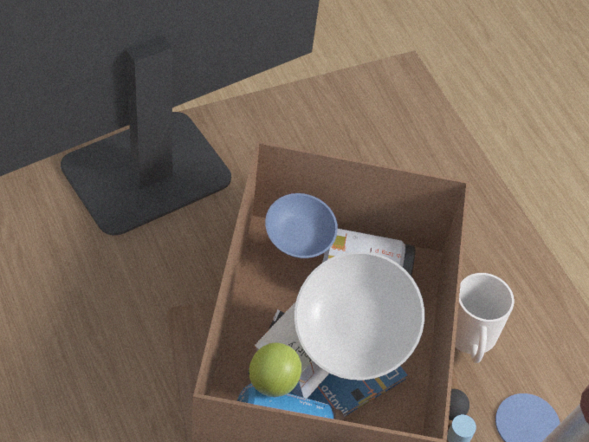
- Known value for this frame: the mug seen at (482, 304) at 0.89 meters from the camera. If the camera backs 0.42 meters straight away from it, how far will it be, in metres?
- 1.31 meters
